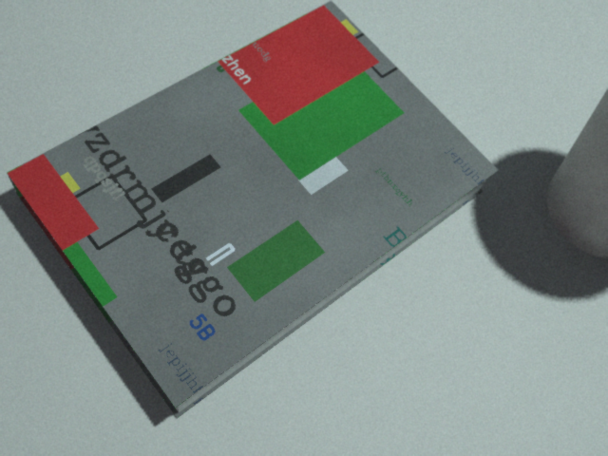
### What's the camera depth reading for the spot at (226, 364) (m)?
0.301

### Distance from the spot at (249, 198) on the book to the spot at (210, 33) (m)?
0.125

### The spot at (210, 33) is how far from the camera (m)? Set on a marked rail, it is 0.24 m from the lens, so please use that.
0.24

